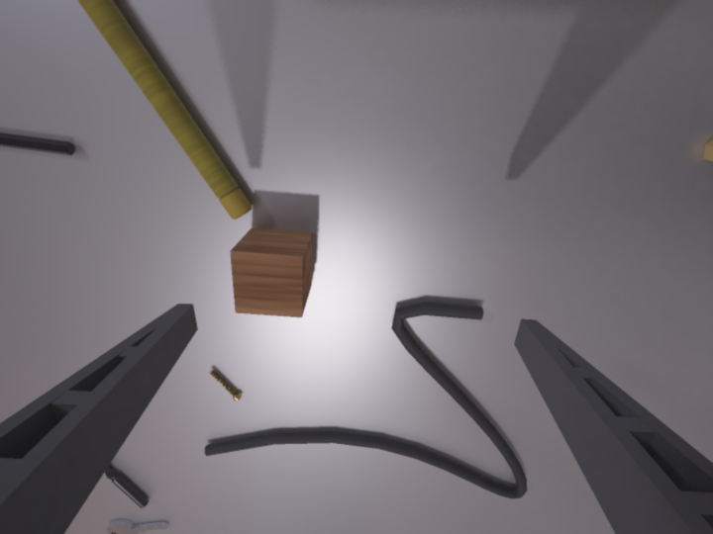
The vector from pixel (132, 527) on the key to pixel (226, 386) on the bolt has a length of 6.5 inches.
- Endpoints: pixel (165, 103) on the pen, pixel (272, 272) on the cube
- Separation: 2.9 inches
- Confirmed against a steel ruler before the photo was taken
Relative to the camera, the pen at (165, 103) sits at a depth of 5.2 inches.
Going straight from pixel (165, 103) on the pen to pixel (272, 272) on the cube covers 2.9 inches.
